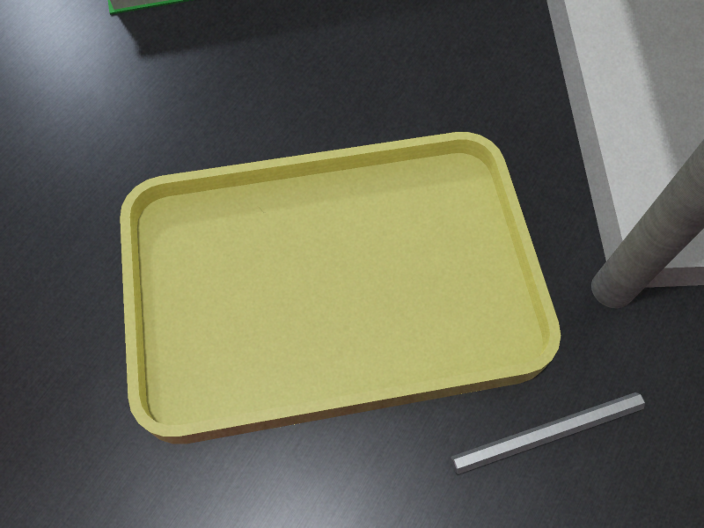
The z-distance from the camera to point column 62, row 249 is 24.5 centimeters.
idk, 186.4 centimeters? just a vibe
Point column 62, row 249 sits 24.5 centimeters from the camera.
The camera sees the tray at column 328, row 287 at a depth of 23.6 centimeters.
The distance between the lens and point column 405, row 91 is 27.7 centimeters.
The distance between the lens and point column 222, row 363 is 22.4 centimeters.
